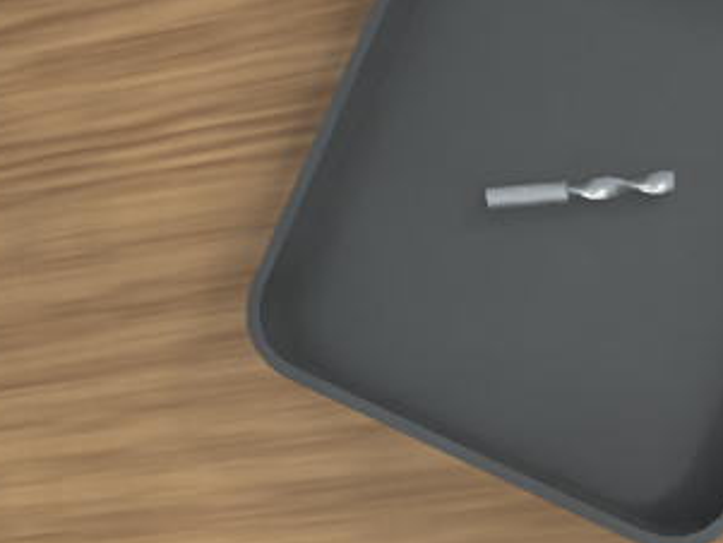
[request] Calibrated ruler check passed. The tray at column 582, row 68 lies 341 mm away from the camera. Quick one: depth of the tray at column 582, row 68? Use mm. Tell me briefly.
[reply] 341 mm from the camera.
